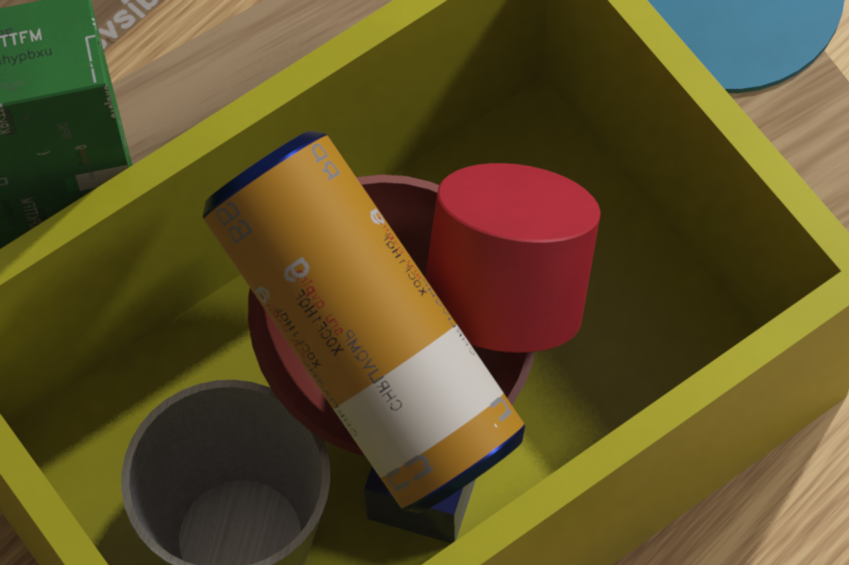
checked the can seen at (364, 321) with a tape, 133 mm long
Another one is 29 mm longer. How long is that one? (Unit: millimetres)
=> It works out to 162 mm.
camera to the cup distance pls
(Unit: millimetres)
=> 1082 mm from the camera.
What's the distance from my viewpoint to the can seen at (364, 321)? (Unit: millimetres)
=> The camera is 951 mm from the can seen at (364, 321).
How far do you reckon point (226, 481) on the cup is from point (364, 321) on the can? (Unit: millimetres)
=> 159 mm
